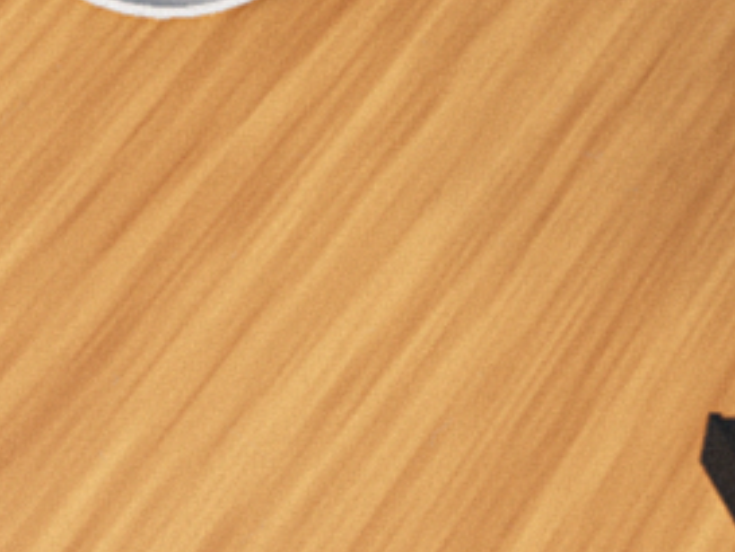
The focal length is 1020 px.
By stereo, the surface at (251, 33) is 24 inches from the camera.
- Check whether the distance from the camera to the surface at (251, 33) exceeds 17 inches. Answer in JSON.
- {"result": true}
